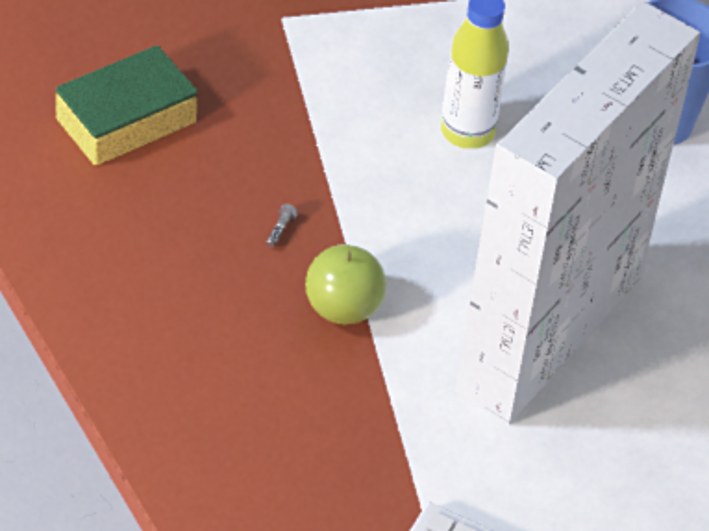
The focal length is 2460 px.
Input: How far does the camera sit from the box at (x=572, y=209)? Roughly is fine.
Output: In camera coordinates, the box at (x=572, y=209) has a depth of 175 centimeters.
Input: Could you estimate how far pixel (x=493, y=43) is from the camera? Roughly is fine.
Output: The depth of pixel (x=493, y=43) is 200 centimeters.
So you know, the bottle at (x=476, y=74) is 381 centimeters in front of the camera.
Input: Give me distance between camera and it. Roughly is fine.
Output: Along the camera's viewing axis, the bottle at (x=476, y=74) is 381 centimeters out.
